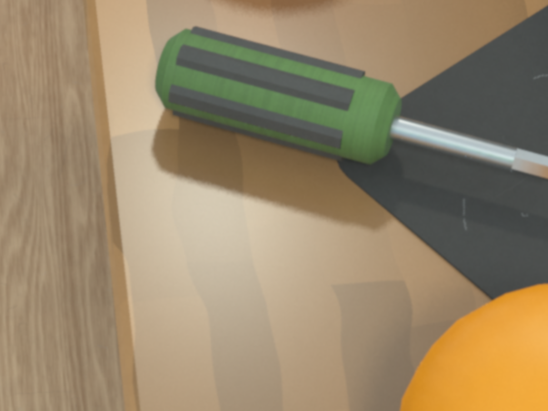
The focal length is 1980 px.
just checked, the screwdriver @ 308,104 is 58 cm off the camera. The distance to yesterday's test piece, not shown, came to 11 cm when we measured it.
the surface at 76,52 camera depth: 177 cm
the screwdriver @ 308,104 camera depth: 58 cm
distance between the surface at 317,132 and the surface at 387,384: 8 cm
